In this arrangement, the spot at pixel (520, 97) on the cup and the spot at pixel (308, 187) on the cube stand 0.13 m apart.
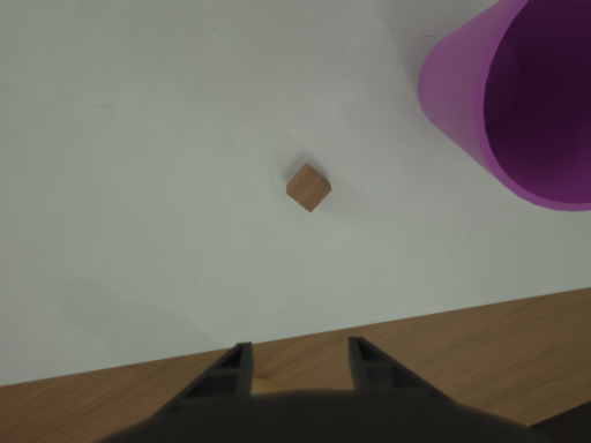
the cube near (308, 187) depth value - 0.23 m
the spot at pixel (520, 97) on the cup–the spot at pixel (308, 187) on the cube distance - 0.13 m
